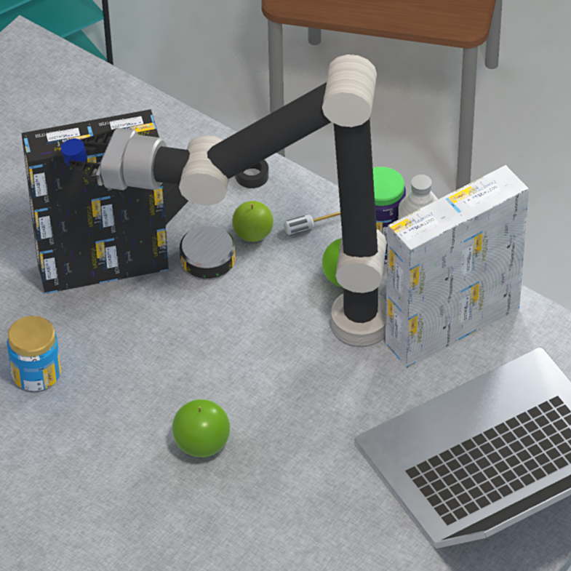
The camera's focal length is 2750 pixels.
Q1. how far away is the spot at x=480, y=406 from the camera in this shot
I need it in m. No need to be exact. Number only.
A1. 4

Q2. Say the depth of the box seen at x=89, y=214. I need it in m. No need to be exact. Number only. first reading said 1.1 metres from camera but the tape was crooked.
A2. 4.1

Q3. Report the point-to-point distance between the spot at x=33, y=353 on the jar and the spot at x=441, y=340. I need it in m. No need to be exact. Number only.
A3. 0.6

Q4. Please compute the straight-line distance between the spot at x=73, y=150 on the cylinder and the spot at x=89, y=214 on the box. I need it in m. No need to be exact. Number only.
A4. 0.2

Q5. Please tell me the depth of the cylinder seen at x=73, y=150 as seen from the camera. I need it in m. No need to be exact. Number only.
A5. 3.9

